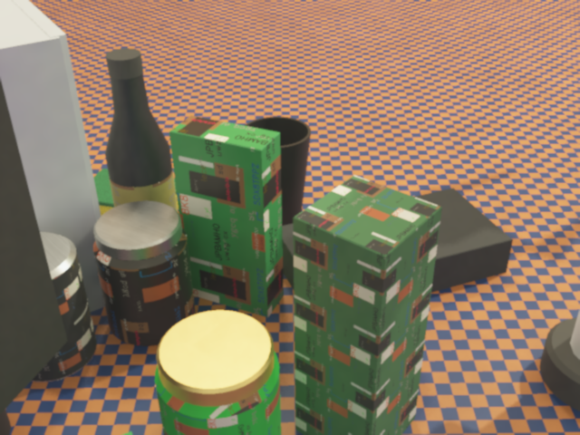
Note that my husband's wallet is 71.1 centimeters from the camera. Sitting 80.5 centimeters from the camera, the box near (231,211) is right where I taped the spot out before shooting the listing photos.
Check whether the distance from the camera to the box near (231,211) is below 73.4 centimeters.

nope

